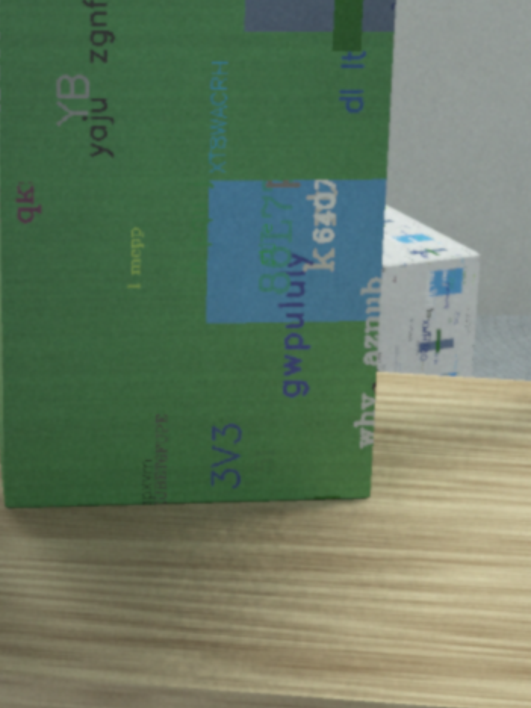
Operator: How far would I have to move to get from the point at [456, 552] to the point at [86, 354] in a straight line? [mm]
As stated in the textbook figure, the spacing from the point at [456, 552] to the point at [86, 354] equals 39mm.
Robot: I'll go with the given 39mm.
